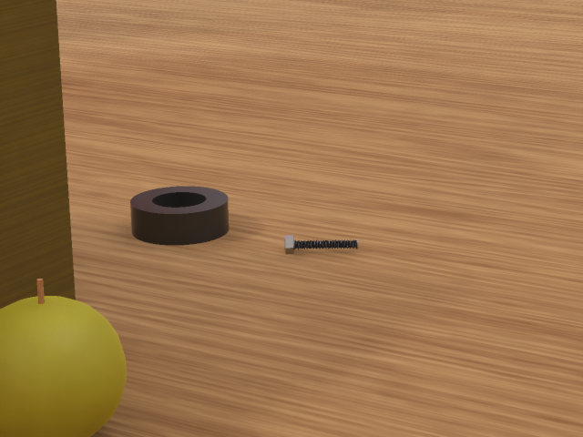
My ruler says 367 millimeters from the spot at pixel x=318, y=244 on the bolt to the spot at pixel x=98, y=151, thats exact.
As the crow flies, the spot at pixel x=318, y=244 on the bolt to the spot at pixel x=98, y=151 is 367 millimeters.
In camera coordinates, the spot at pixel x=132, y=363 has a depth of 921 millimeters.
